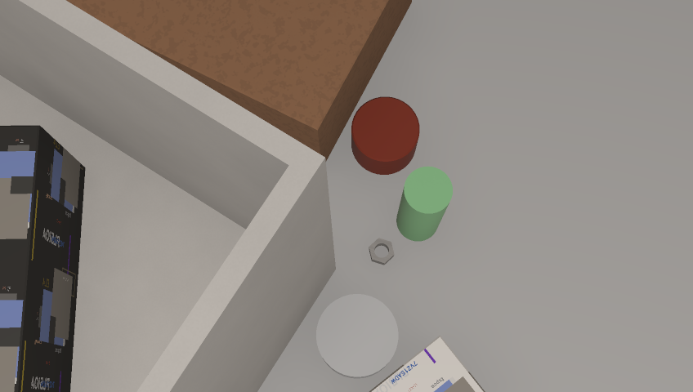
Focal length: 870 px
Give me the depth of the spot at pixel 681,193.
Approx. 49.9 cm.
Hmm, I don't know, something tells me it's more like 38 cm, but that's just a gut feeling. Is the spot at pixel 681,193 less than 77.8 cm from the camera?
Yes.
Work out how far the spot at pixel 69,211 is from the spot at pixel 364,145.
Approx. 16.5 cm.
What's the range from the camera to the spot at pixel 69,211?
Approx. 47 cm.
